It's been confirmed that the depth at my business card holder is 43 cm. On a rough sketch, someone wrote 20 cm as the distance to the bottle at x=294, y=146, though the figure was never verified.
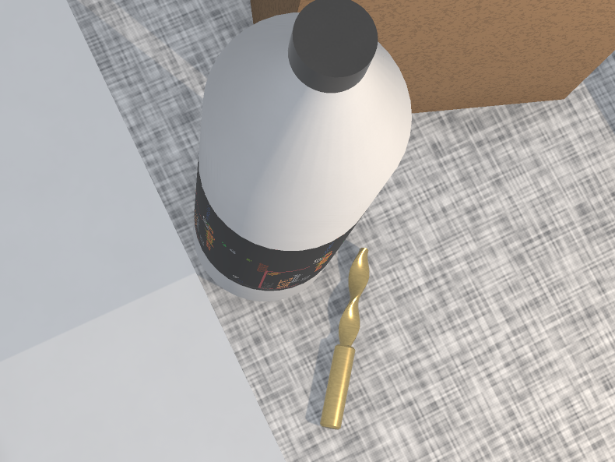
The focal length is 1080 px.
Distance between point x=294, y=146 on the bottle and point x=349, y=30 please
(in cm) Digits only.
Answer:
5.6
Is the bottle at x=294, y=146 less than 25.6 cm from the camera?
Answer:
nope
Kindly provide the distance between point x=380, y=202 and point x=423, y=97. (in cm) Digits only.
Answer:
7.2
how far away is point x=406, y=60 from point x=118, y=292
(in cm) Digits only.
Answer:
87.9
